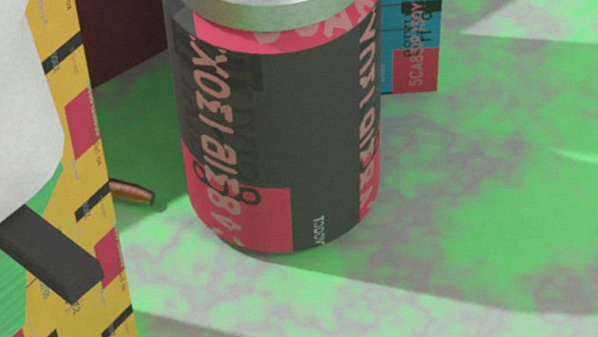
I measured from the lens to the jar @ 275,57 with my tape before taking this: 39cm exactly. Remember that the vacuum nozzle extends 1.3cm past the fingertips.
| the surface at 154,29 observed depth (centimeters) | 50.9 |
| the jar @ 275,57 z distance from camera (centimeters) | 39 |
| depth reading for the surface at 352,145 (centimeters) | 42.8 |
